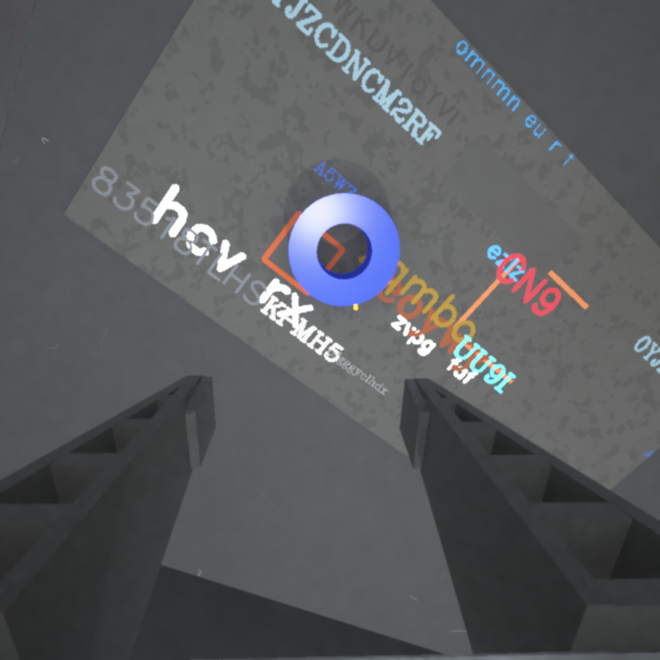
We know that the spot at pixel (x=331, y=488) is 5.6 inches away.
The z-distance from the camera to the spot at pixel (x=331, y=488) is 5.6 inches.
